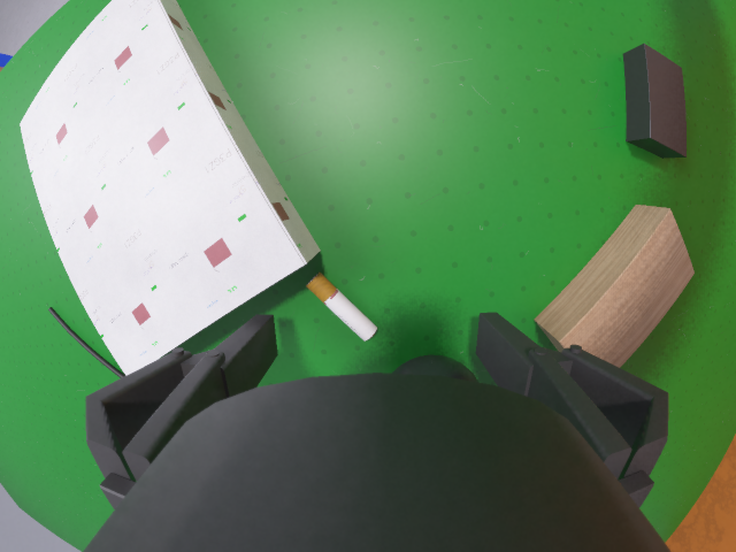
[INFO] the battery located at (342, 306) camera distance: 17 centimeters
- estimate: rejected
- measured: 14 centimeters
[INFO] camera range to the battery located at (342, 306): 14 centimeters
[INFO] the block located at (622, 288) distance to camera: 11 centimeters
